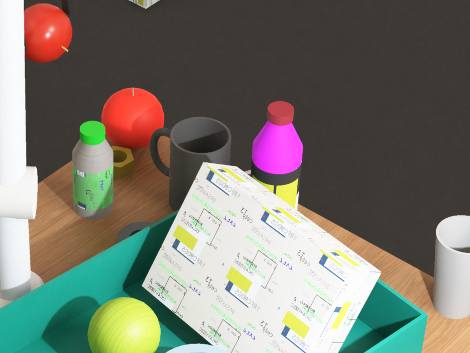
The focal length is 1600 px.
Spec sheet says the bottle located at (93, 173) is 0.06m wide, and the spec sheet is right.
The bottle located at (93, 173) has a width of 0.06m.
